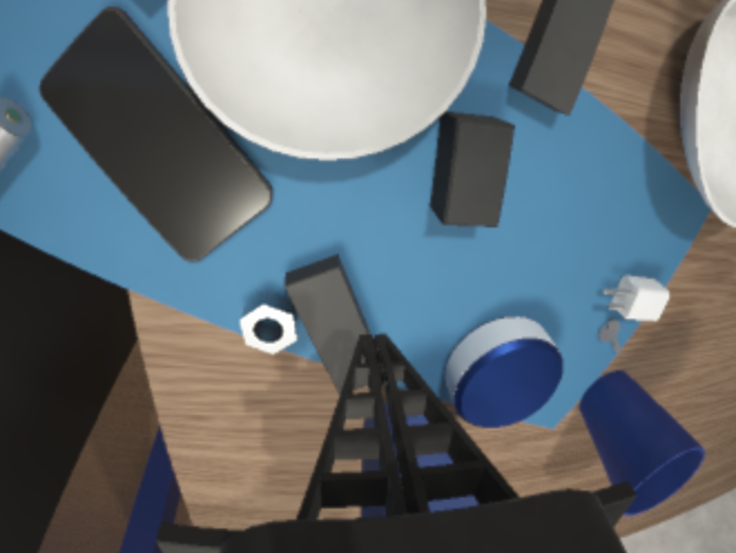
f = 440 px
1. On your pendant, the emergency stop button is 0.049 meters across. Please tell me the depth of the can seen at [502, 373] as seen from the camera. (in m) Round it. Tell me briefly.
Estimated at 0.29 meters.
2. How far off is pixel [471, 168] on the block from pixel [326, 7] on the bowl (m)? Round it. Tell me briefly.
About 0.11 meters, straight-line.
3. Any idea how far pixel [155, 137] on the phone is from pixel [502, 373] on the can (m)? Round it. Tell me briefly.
It comes to 0.26 meters.
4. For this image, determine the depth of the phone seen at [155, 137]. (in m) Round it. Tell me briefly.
0.21 meters.
